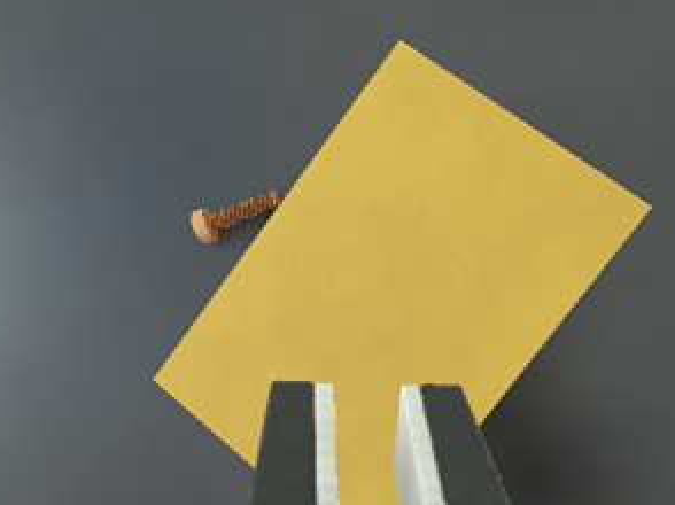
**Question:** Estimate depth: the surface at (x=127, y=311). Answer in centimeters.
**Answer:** 21.9 cm.

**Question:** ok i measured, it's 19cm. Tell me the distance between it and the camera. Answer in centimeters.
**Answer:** 19 cm.

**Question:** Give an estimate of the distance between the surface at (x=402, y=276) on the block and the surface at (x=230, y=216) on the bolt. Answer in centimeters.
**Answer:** 6.1 cm.

